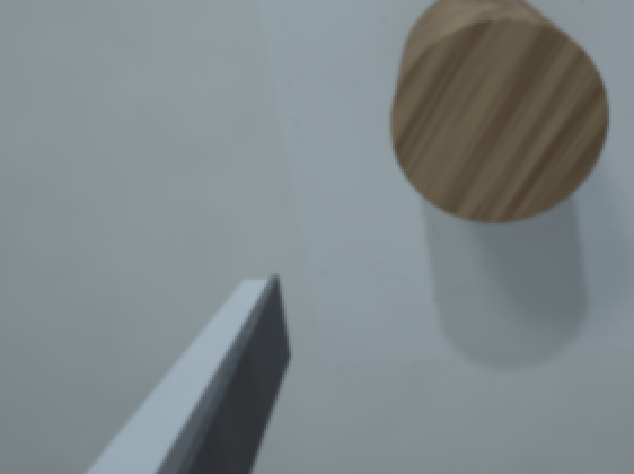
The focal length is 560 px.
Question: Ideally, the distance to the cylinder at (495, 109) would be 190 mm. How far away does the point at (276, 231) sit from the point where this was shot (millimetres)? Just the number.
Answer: 255

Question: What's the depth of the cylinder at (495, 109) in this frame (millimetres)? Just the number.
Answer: 141

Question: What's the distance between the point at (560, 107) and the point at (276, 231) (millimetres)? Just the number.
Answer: 146

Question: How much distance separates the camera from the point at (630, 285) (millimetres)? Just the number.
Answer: 237

